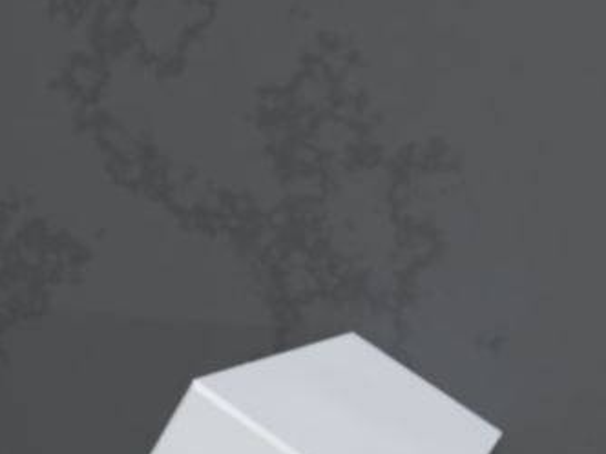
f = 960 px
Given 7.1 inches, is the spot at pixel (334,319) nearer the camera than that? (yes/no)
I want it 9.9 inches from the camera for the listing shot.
no
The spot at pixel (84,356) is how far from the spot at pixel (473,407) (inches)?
Just about 3.9 inches.
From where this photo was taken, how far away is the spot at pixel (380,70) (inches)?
The camera is 8.9 inches from the spot at pixel (380,70).
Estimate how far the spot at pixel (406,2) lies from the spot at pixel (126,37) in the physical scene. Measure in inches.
2.8 inches or so.
